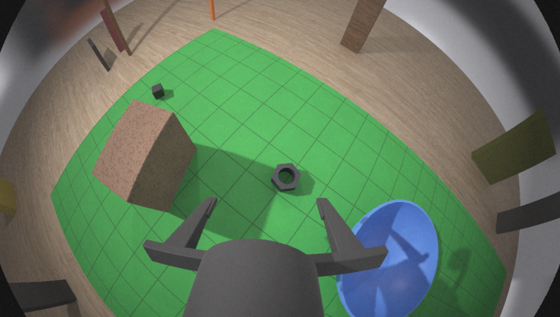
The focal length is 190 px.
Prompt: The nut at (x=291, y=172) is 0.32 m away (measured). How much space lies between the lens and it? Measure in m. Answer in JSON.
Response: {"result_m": 0.32}

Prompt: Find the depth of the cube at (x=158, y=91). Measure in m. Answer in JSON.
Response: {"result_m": 0.34}

